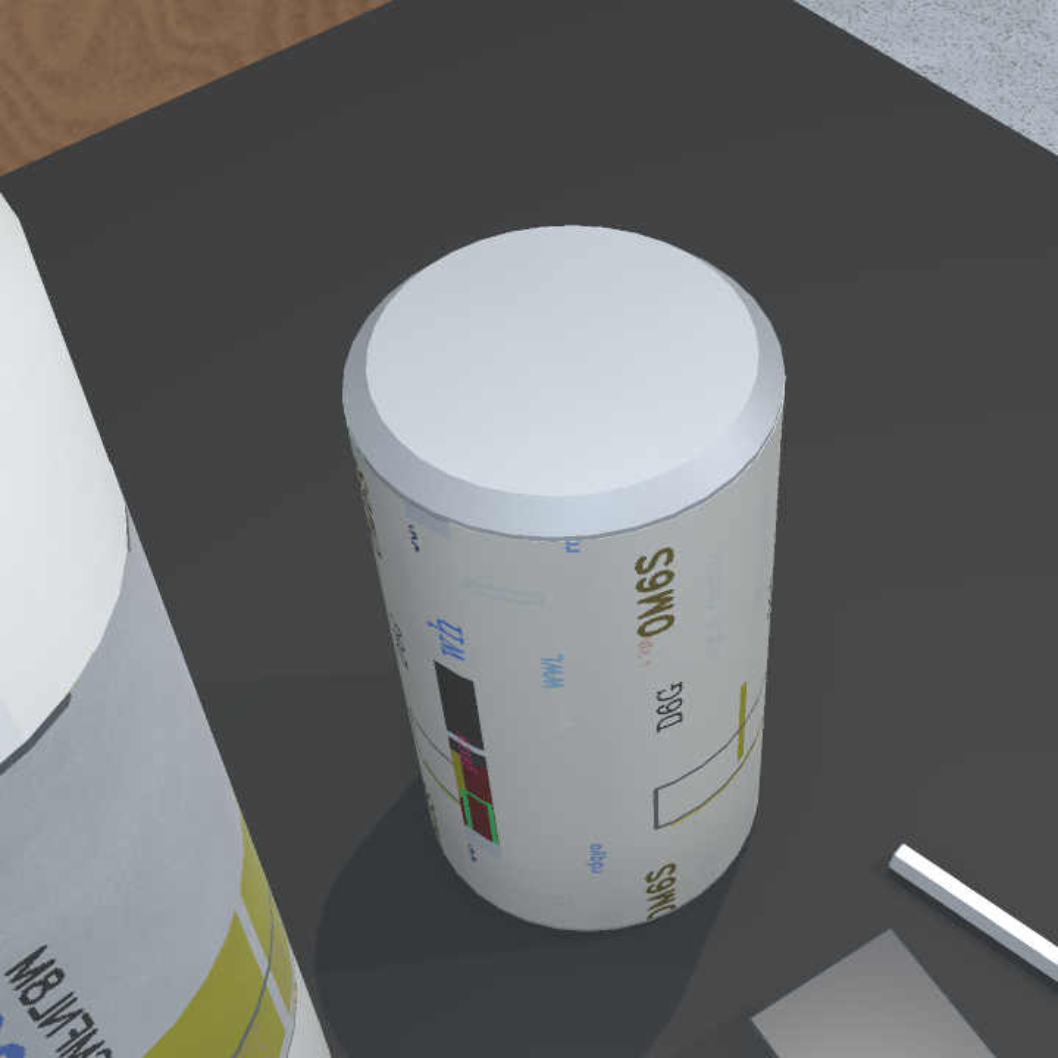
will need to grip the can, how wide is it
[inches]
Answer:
2.5 in
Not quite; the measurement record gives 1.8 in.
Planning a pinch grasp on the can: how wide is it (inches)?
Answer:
1.8 in
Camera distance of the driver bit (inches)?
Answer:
9.1 in
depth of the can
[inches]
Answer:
6.8 in
